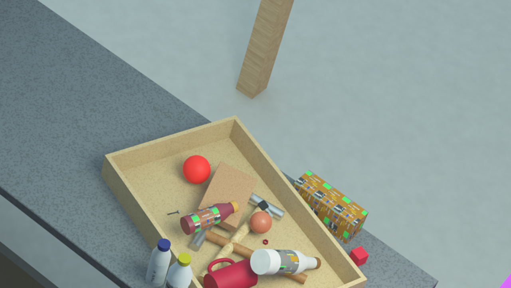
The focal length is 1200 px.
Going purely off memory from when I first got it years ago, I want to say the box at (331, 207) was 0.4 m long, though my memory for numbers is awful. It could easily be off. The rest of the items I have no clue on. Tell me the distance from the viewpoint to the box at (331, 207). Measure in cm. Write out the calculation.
Real span ≈ 20.9 cm
Edges: (293, 182), (360, 230)
Span in pixels = sqrt((360 - 293)^2 + (230 - 182)^2) = 82 px
Distance = focal length * real span / span in pixels = 1200 * 20.9 / 82 = 305.9 cm
